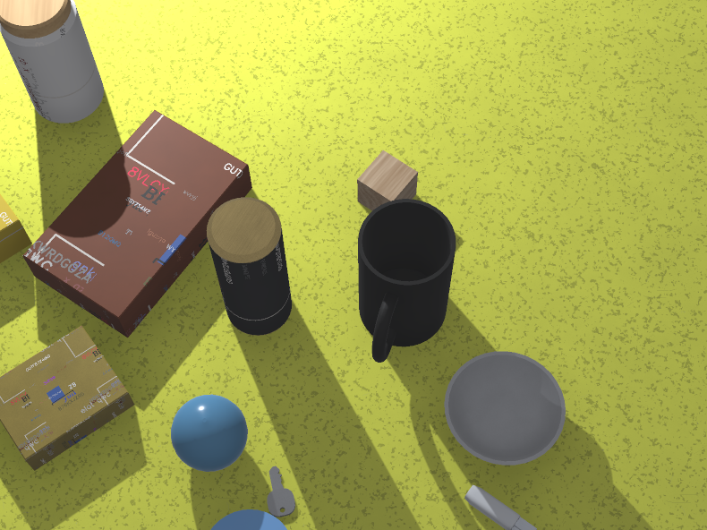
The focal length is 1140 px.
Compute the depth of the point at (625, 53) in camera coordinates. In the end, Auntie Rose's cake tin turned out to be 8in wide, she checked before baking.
40.6in.
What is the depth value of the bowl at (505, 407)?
34.4in.
